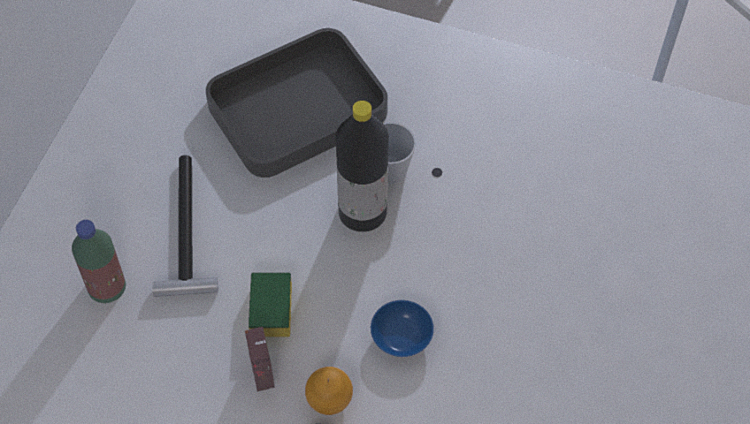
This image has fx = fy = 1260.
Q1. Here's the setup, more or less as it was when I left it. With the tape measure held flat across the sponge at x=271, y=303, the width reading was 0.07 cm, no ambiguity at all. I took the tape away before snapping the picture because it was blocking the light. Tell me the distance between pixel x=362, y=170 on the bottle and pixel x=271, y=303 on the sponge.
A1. 0.28 m.

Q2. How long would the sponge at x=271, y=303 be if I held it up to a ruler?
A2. 0.11 m.

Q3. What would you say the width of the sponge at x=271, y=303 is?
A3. I think there's been a mix-up: it looks like 0.07 m, not 0.07 cm.

